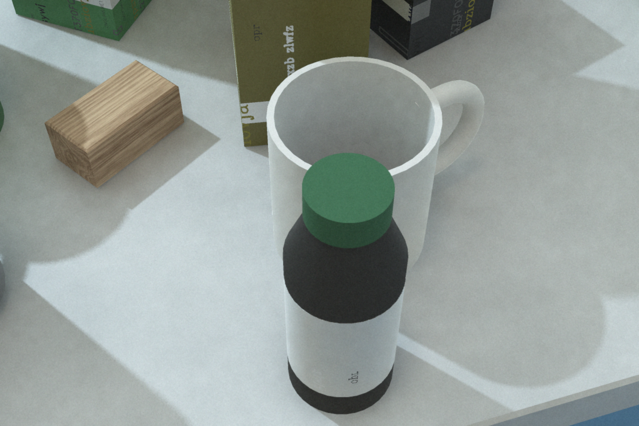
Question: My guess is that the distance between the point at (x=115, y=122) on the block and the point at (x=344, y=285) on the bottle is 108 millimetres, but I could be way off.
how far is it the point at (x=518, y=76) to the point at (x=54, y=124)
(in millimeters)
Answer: About 248 millimetres.

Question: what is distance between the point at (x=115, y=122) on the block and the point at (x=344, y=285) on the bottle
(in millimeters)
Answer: I'd say 183 millimetres.

